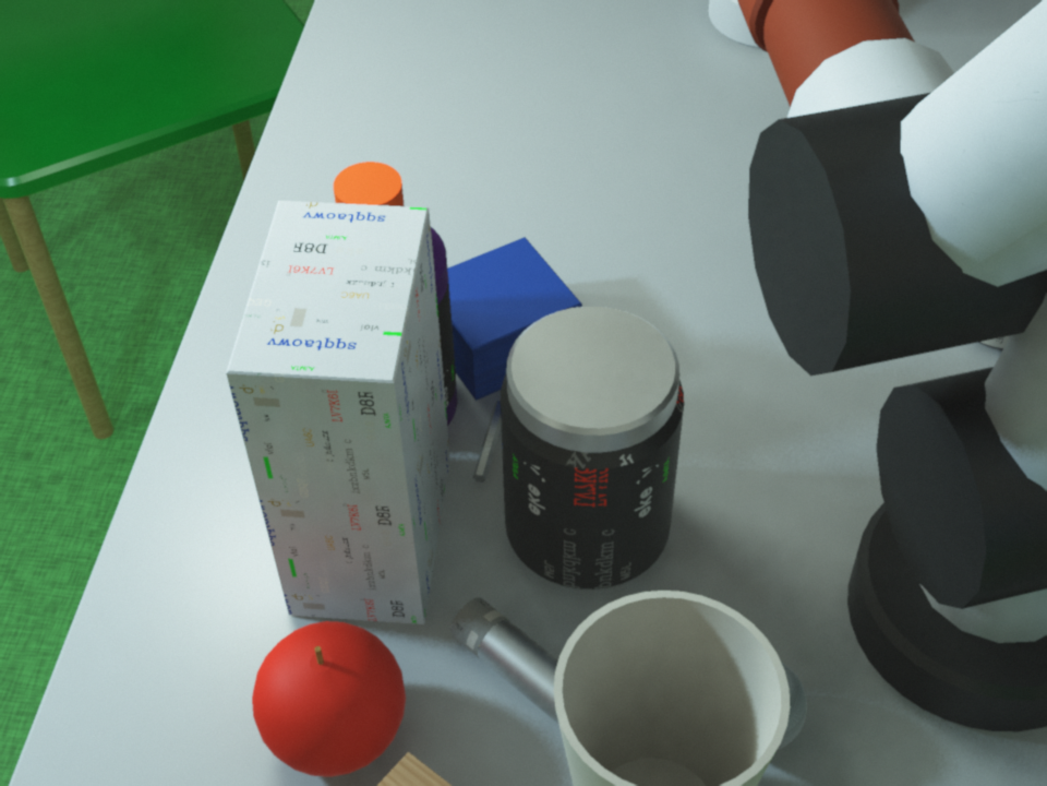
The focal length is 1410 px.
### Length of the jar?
5.1 in

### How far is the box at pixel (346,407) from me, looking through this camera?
20.6 in

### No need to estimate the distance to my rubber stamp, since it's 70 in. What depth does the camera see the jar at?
22.3 in

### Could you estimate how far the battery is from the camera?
23.7 in

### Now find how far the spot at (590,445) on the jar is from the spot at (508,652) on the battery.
4 in

